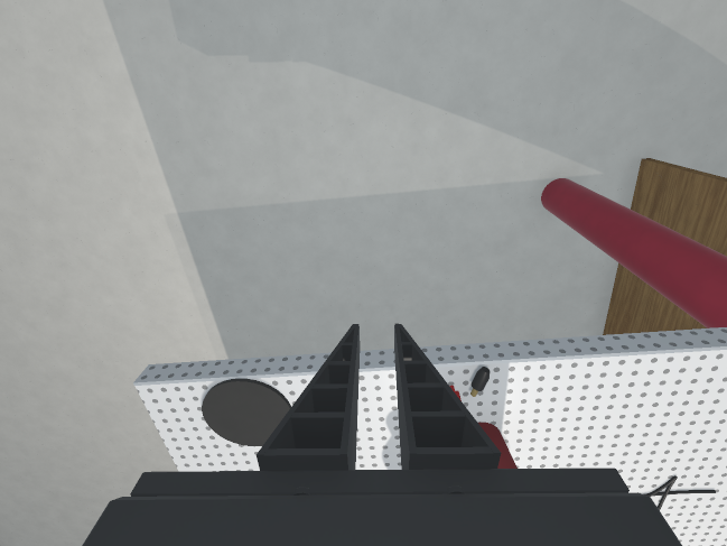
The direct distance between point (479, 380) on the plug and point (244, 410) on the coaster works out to 8.9 inches.
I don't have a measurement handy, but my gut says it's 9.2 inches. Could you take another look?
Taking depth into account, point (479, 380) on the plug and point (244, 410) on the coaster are 8.9 inches apart.
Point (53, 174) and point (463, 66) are 42.2 inches apart.
